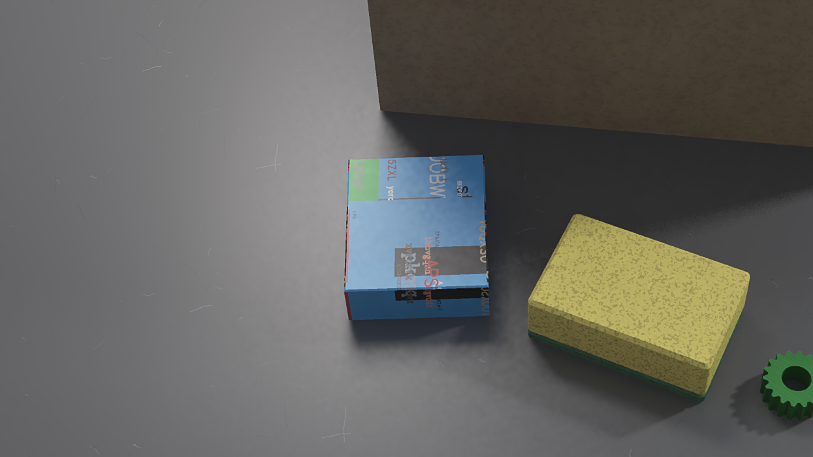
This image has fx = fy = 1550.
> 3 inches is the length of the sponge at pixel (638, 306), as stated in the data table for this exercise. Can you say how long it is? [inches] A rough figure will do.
3 inches
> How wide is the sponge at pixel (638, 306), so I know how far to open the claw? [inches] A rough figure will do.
~2 inches
